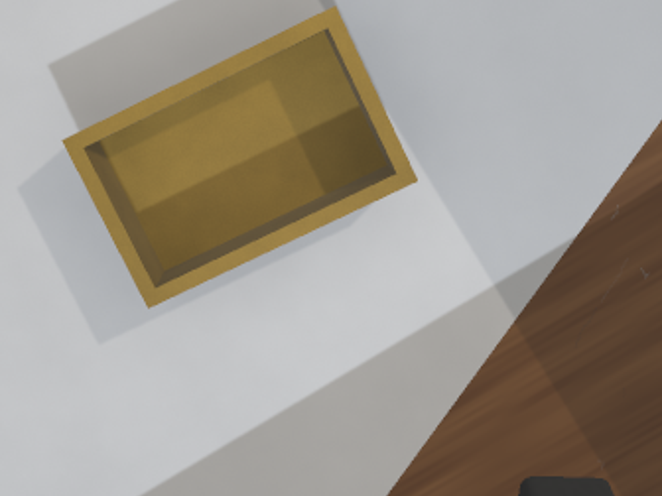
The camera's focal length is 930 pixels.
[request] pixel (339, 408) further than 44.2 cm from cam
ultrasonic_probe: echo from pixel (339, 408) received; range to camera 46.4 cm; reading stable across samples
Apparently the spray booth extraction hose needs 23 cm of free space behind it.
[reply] Yes.
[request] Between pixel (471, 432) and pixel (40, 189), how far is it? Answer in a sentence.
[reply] The straight-line distance between pixel (40, 189) and pixel (471, 432) is 24.1 cm.
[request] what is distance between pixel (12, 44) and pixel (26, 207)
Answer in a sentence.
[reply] The straight-line distance between pixel (12, 44) and pixel (26, 207) is 7.8 cm.
